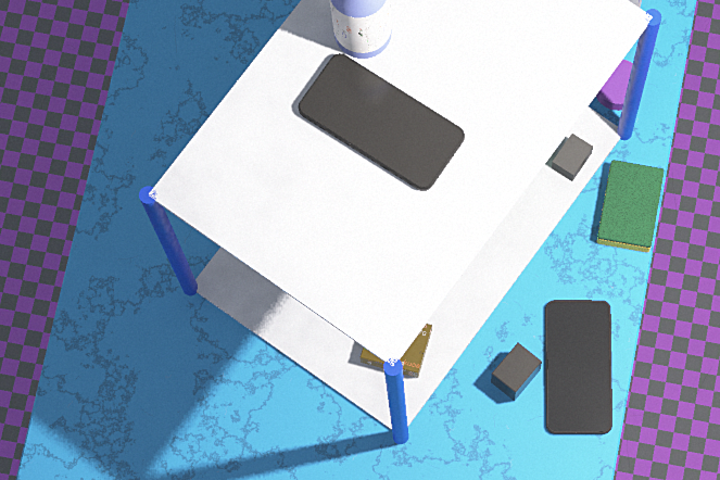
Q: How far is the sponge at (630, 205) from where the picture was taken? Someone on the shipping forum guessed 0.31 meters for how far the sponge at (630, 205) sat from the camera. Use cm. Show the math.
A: Actual span ≈ 9.5 cm
Edges: (623, 248), (638, 163)
Apparent span = √((638 − 623)² + (248 − 163)²) = 86 px
Focal length ≈ 2080 px
Depth = focal length × actual span ÷ apparent span = 2080 × 9.5 ÷ 86 = 229.8 cm
